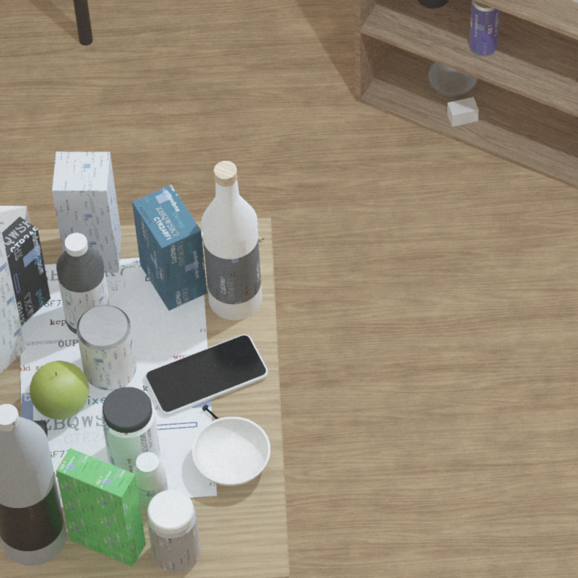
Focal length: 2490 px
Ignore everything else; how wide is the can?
I'd say 0.07 m.
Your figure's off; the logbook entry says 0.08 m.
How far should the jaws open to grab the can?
0.08 m, as you mentioned.
